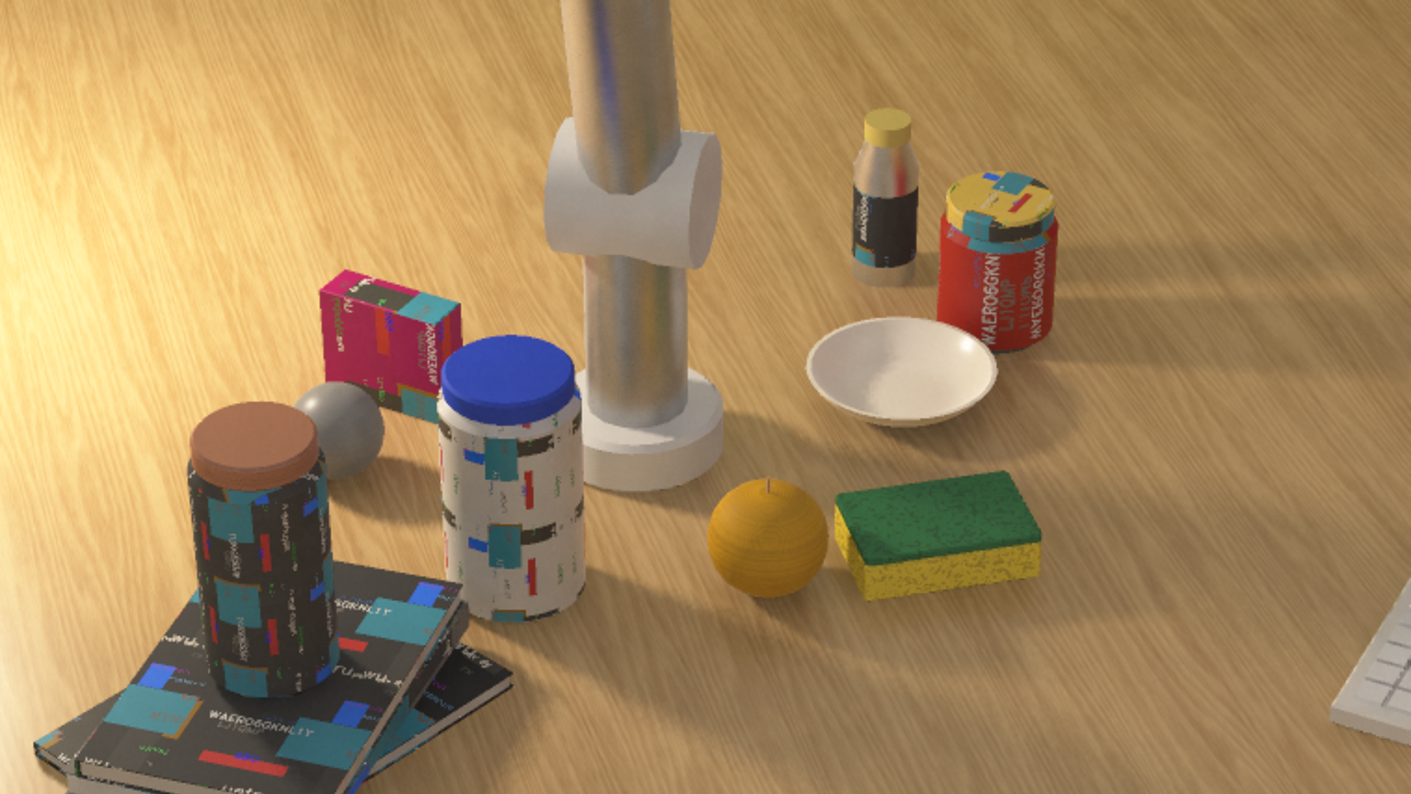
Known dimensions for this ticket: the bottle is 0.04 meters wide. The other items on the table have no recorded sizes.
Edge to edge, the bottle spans 0.04 meters.
